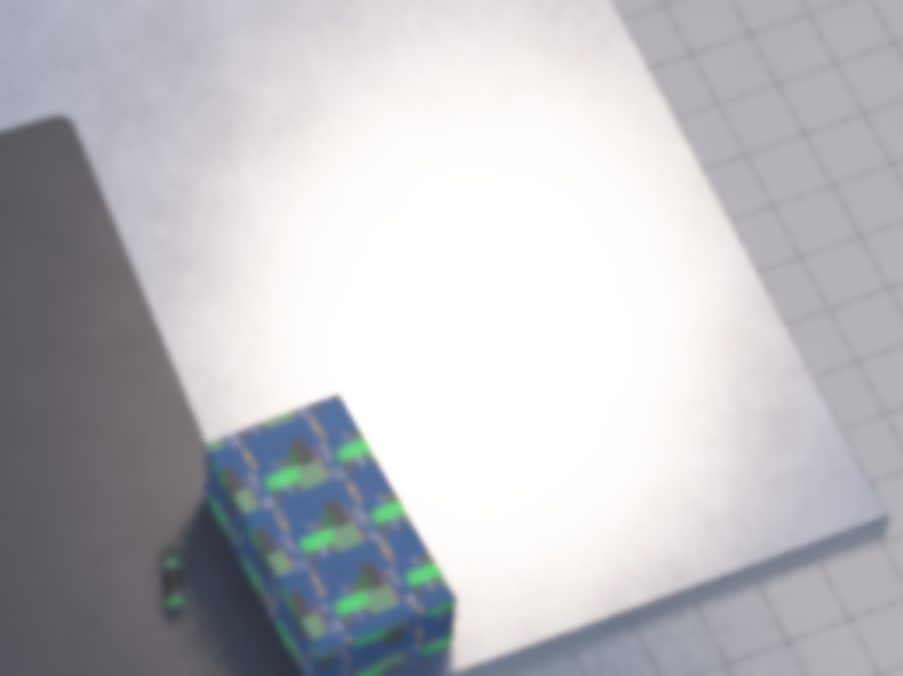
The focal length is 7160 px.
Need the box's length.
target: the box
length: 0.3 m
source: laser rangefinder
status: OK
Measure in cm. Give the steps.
Real size = 30.0 cm, as given
Answer: 30.0 cm
